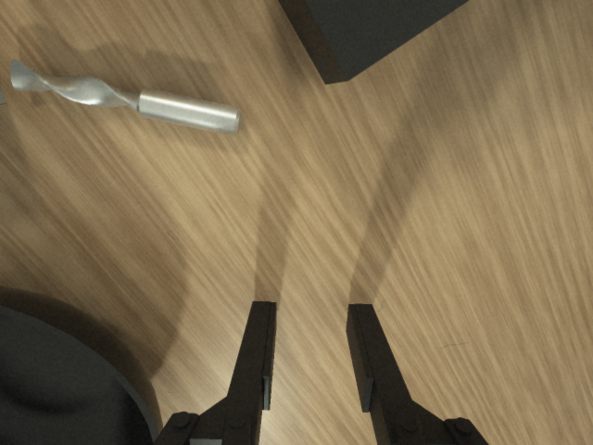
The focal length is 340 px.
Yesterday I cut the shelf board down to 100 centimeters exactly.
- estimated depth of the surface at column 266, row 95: 12.4 centimeters.
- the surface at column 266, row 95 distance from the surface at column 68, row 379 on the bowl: 16.1 centimeters.
